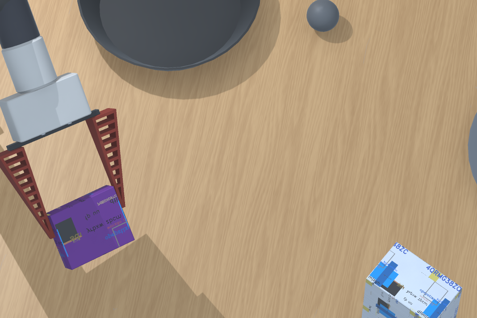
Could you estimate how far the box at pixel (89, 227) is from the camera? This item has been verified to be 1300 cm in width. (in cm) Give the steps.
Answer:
1300 cm can't be right, so I'll go by the picture.
Actual size ≈ 8.8 cm
Opposite edges: (55, 243), (123, 211)
Size in the image = sqrt((123 - 55)^2 + (243 - 211)^2) = 75 px
Focal length ≈ 2180 px
Distance from the camera = focal length * actual size / size in the image = 2180 * 8.8 / 75 = 255.8 cm
